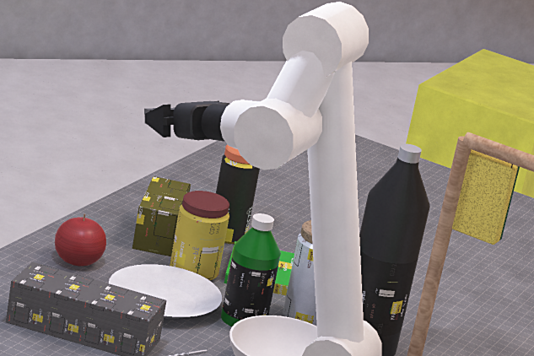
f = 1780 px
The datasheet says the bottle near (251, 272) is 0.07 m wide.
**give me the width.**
0.07 m wide.

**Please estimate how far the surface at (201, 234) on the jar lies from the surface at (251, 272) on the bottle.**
0.16 m

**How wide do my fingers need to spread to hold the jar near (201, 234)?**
0.08 m wide.

